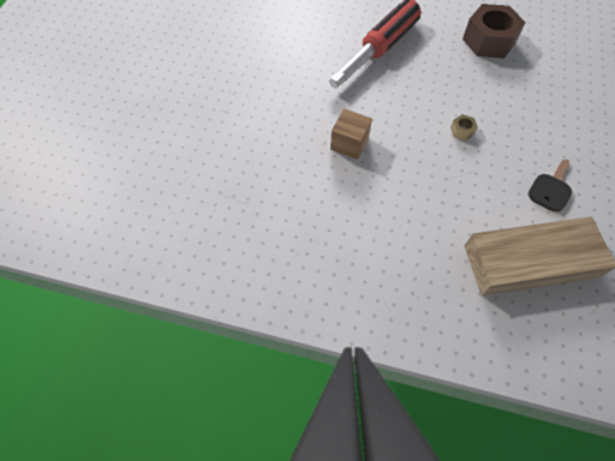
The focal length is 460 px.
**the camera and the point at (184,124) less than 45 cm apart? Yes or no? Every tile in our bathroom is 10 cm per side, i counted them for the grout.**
Yes

